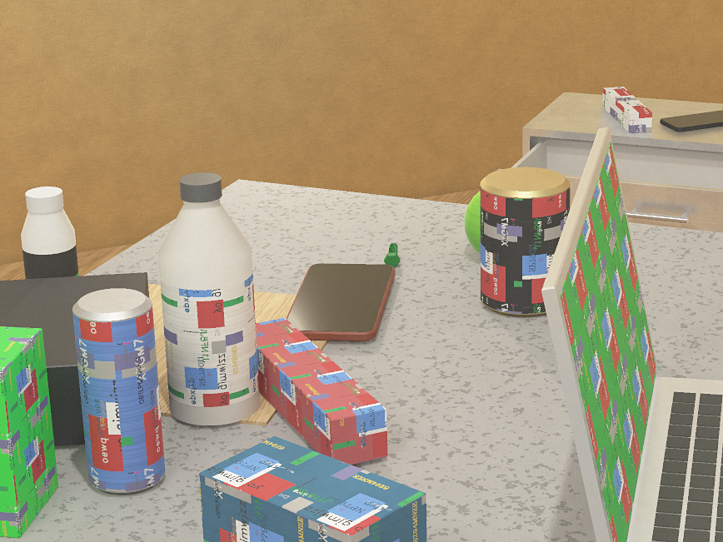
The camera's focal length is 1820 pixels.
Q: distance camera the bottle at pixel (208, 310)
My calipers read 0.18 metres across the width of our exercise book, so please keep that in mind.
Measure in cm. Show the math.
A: True size ≈ 6.7 cm
Edges: (161, 302), (253, 295)
Size in pixels = √((253 − 161)² + (302 − 295)²) = 92 px
Distance from the camera = focal length × true size ÷ size in pixels = 1820 × 6.7 ÷ 92 = 132.5 cm
